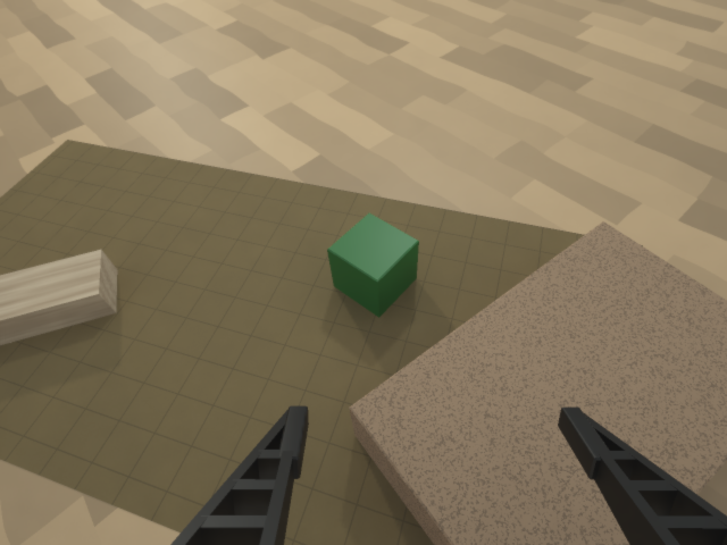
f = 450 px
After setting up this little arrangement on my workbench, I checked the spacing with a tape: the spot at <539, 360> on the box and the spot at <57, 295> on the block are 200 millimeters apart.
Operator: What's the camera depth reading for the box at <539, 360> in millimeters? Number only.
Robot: 152
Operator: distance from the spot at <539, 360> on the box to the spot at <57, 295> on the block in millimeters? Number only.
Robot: 200
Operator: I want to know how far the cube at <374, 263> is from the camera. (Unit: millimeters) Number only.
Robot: 183
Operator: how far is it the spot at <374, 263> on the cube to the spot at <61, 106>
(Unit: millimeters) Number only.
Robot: 287
